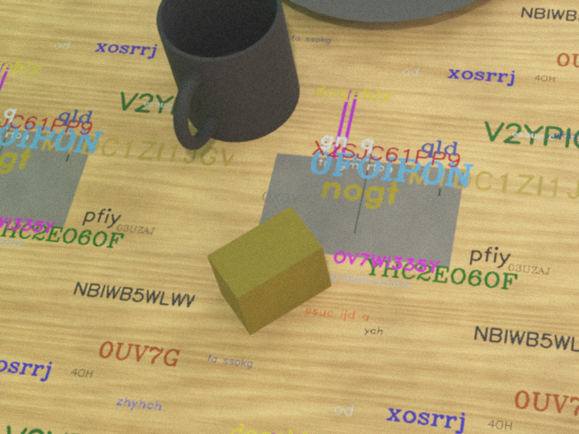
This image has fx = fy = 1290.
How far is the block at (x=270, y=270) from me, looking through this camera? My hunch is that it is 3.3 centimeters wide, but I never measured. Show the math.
True size: about 7.1 cm
Endpoints: (224, 297), (317, 241)
Apparent size = sqrt((317 - 224)^2 + (297 - 241)^2) = 109 px
Distance from the camera = focal length * true size / apparent size = 1290 * 7.1 / 109 = 84.0 cm
